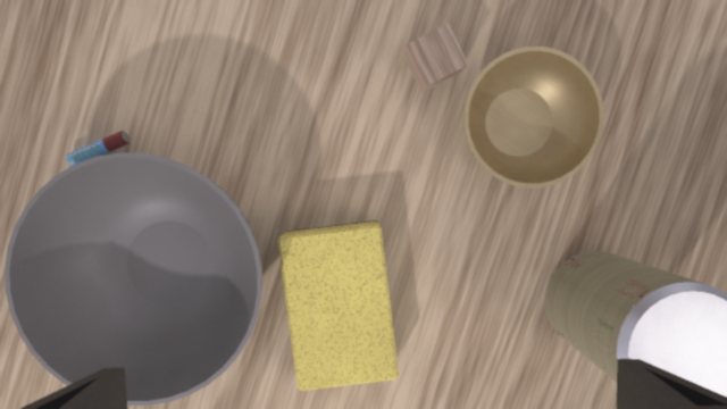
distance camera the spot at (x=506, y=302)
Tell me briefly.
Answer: The camera is 366 mm from the spot at (x=506, y=302).
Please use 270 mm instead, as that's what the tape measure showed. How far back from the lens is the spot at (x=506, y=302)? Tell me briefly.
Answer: 270 mm from the camera.
